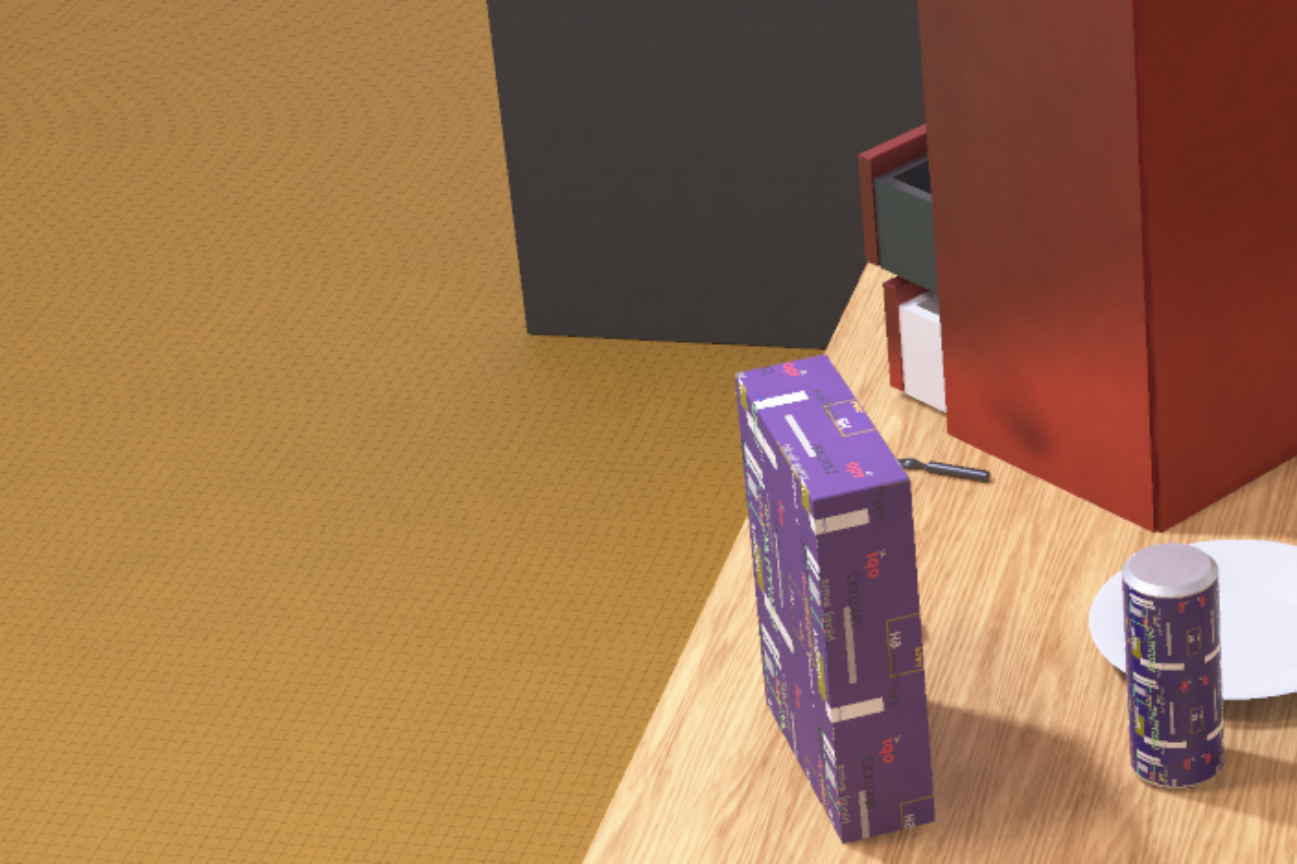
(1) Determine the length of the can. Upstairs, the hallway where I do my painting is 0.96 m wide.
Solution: ~0.14 m.
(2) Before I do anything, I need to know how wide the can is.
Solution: ~0.05 m.
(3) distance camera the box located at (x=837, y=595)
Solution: ~2.06 m.
